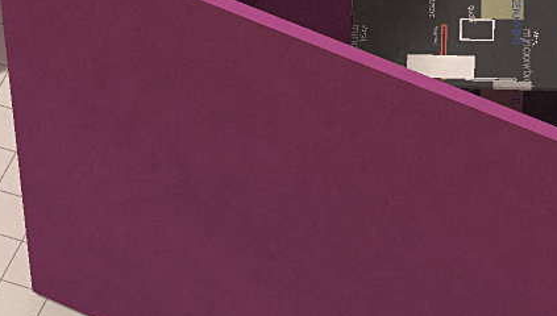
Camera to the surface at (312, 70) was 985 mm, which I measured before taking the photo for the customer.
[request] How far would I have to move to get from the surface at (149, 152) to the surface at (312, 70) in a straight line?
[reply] 93 mm
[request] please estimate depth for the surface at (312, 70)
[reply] 985 mm
